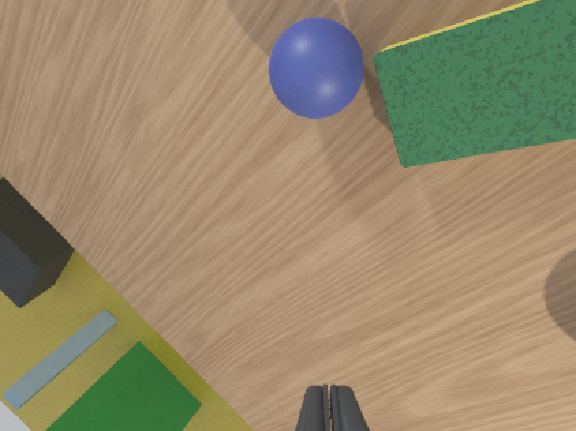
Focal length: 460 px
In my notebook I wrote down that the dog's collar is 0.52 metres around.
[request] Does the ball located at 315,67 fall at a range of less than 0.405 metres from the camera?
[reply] Yes
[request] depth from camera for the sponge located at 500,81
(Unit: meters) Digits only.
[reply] 0.242
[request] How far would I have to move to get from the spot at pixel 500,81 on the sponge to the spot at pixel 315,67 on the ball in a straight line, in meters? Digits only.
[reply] 0.095
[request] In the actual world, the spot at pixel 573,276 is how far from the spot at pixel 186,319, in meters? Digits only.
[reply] 0.379
